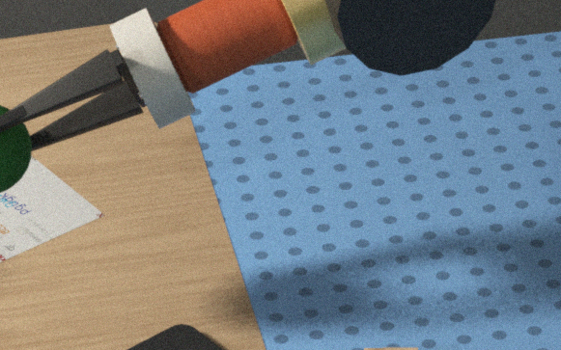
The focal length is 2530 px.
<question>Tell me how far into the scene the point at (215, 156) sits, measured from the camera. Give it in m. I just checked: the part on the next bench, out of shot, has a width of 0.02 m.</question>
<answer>It's roughly 1.77 m from the lens.</answer>
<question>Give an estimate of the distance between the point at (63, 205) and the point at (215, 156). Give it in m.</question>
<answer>approx 0.12 m</answer>
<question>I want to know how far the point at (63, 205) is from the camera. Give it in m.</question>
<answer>The camera is 1.73 m from the point at (63, 205).</answer>
